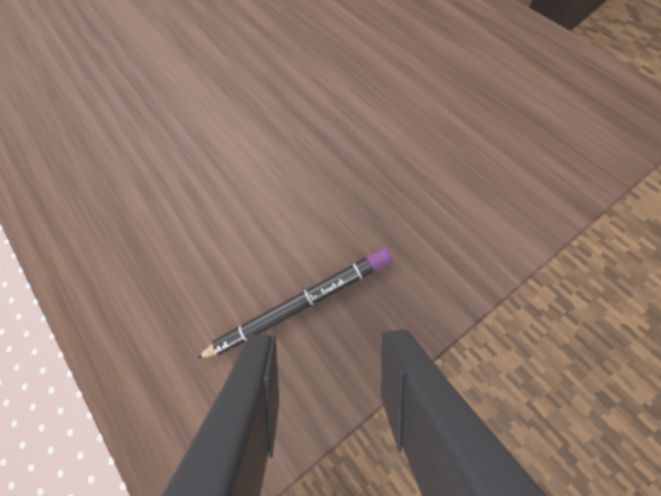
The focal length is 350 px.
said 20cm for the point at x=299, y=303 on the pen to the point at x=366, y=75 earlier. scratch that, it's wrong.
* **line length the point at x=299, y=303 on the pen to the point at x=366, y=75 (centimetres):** 17.1
